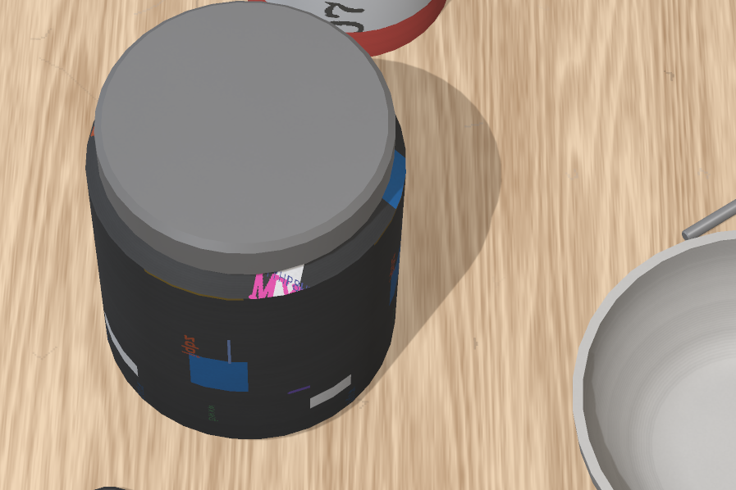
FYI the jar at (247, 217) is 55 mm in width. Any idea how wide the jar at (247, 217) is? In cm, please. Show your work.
Real size = 5.5 cm, as given
So the width is 5.5 cm.
